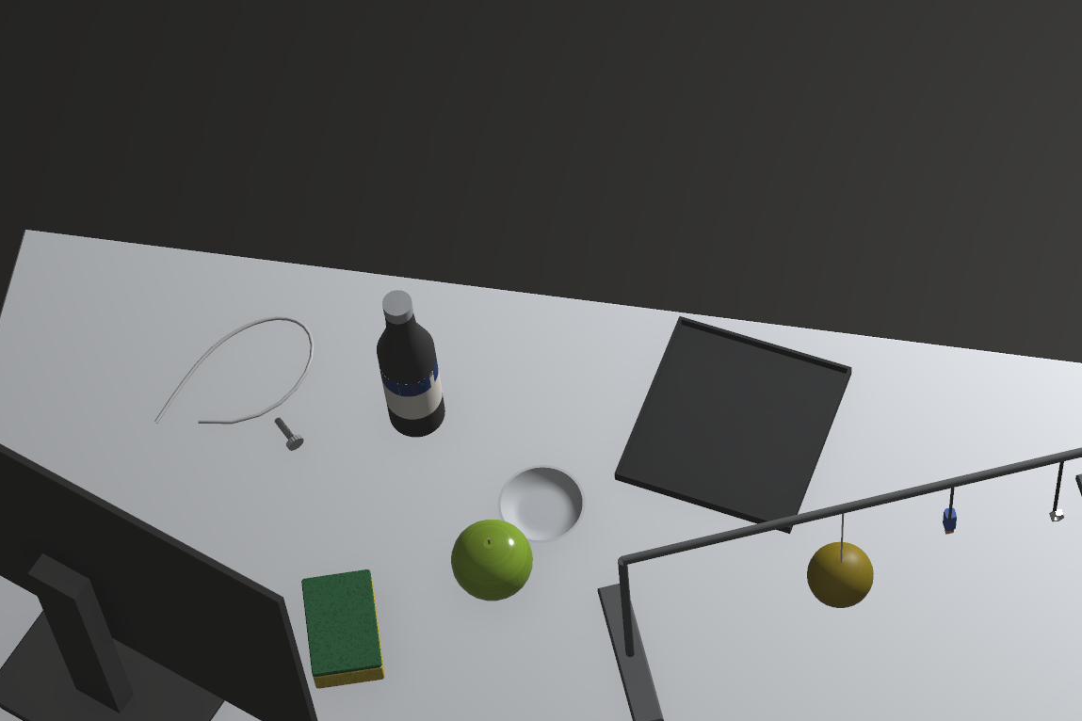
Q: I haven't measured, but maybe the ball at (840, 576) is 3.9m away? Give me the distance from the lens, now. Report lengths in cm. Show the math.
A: Actual size ≈ 6.5 cm
Edge pixels: (807, 575), (873, 575)
Size in the image = 873 - 807 = 66 px
Focal length ≈ 3530 px
Depth = focal length · actual size / size in the image = 3530 · 6.5 / 66 = 347.7 cm
